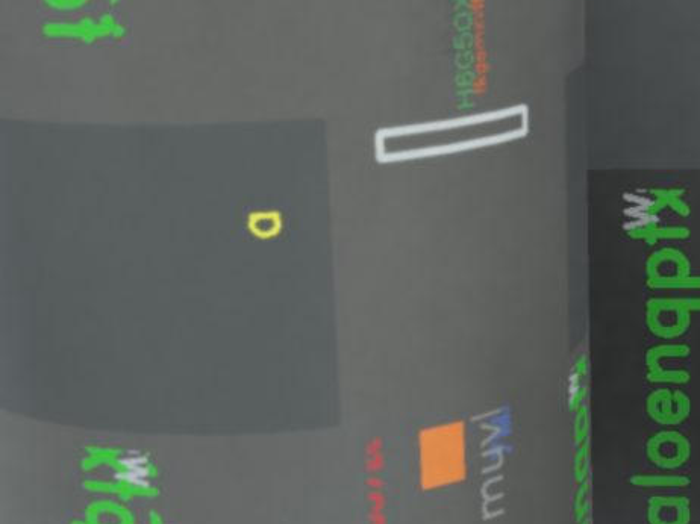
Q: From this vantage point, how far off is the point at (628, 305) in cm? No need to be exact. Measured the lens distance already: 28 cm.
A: 28
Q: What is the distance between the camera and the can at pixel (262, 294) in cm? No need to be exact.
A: 19
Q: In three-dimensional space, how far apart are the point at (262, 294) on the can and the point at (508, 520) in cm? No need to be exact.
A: 4
